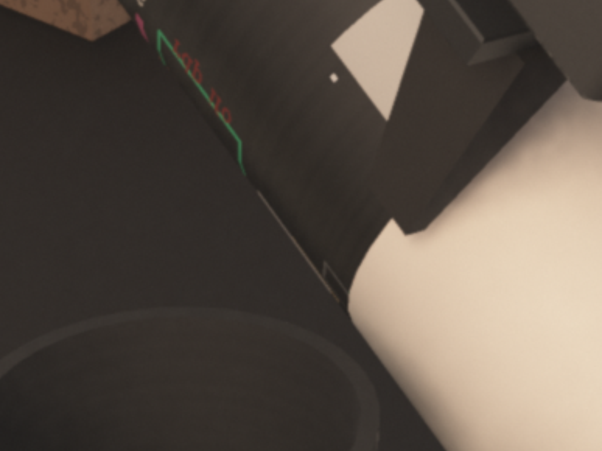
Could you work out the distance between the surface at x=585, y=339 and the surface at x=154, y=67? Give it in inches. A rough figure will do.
12 inches

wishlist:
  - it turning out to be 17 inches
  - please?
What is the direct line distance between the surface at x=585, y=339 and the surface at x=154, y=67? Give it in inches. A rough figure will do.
12 inches

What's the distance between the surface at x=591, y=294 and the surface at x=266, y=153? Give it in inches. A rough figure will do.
3 inches

